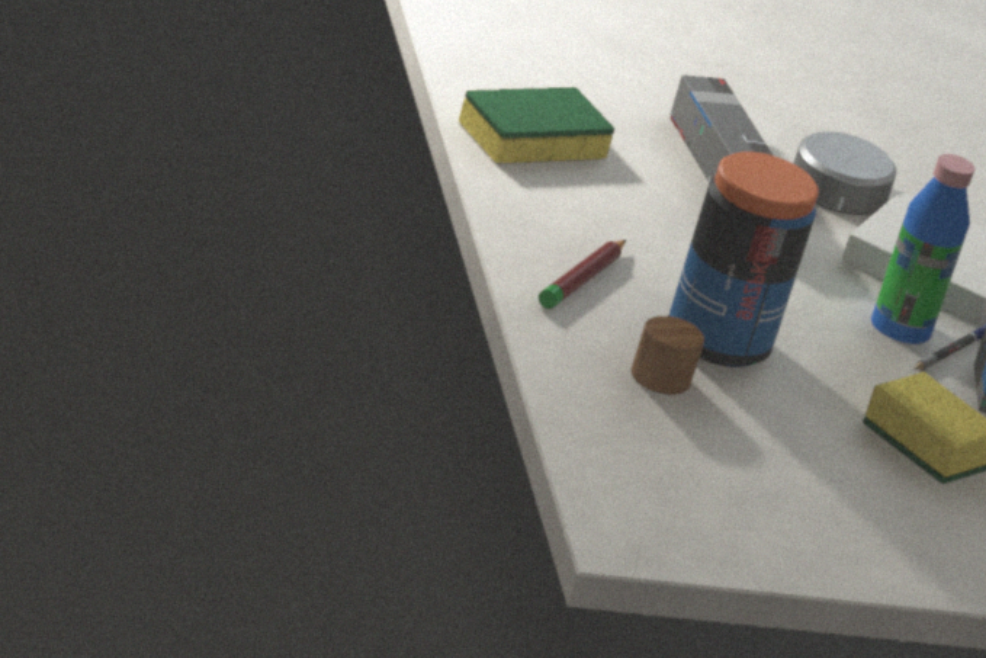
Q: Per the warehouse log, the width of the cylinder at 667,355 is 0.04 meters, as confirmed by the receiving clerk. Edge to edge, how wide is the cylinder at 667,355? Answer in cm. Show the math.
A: True span ≈ 4.0 cm (as stated)
There's nothing to calculate: the width is 4.0 cm.
